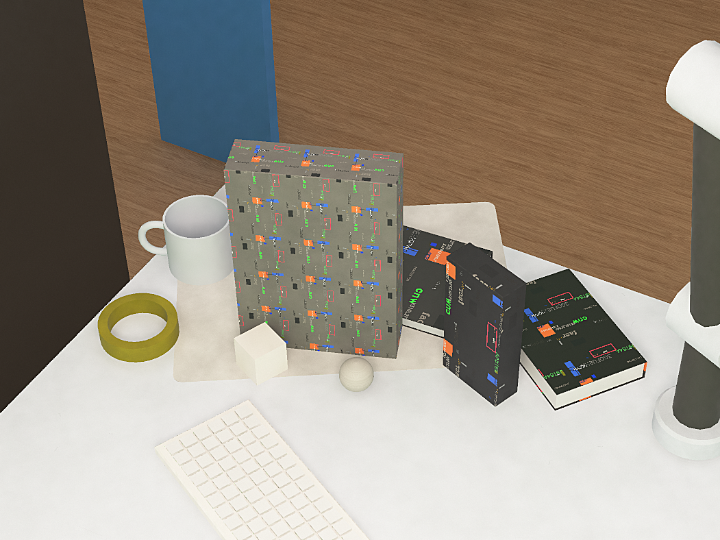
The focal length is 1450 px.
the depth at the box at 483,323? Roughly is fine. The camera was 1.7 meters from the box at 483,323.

According to the information above, 1.7 meters.

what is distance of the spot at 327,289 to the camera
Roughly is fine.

It's 1.8 meters away.

